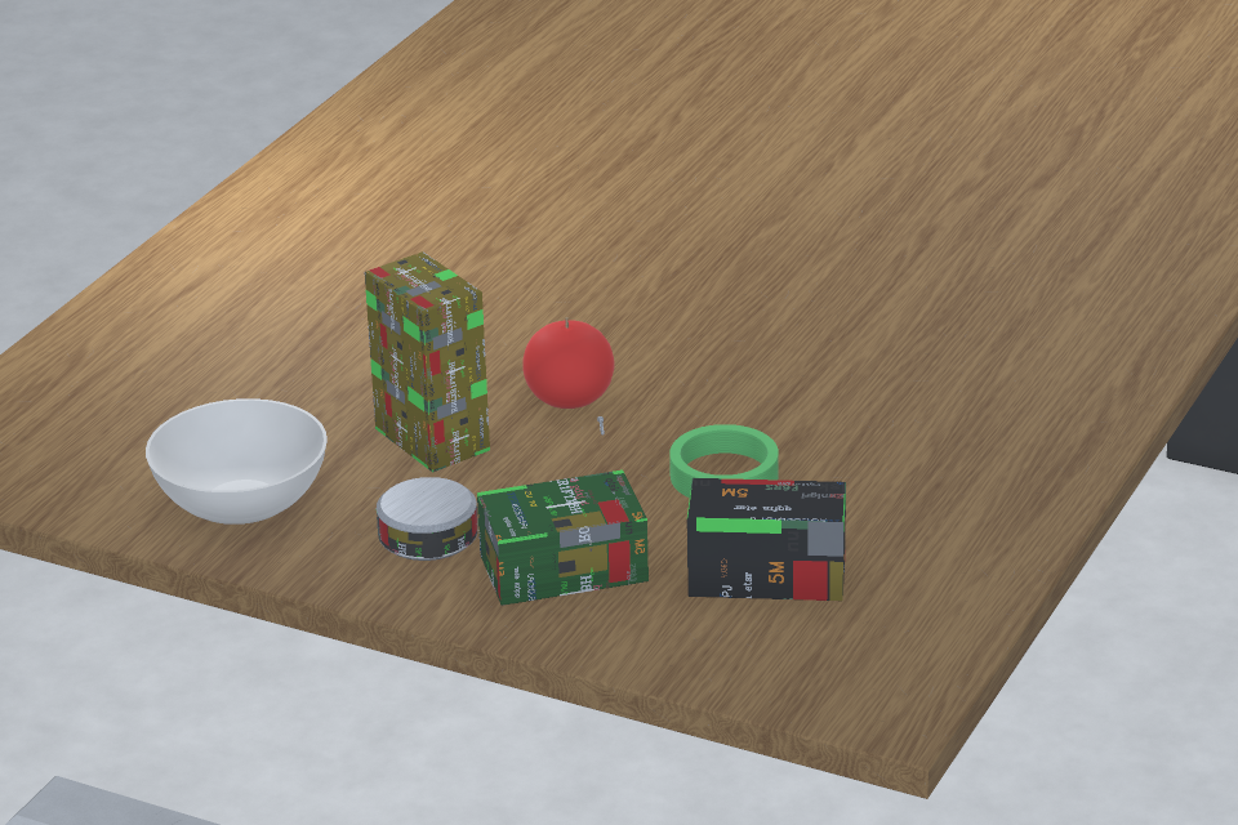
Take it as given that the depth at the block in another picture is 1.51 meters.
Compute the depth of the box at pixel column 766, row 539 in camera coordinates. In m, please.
approx. 2.77 meters
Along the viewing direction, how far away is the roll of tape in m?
approx. 3 meters
